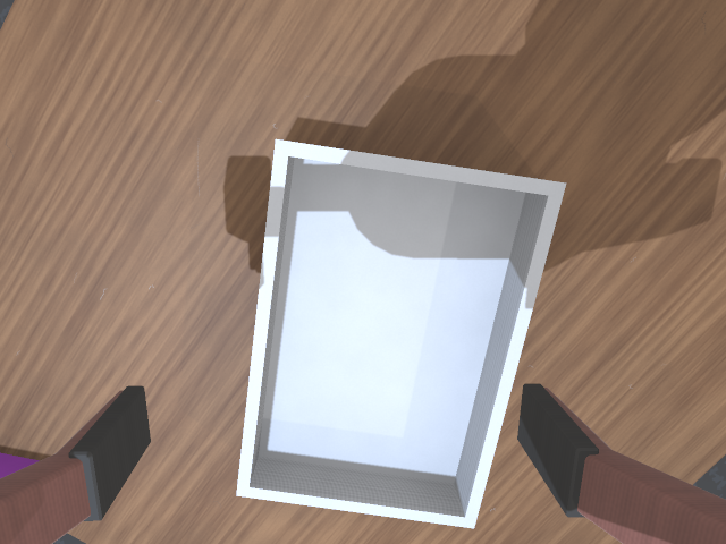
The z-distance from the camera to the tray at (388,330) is 21.6 cm.
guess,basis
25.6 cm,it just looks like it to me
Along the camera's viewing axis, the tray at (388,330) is 21.6 cm out.
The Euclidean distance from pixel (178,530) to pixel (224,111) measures 21.9 cm.
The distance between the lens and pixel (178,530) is 24.3 cm.
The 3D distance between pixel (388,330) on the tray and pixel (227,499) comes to 12.7 cm.
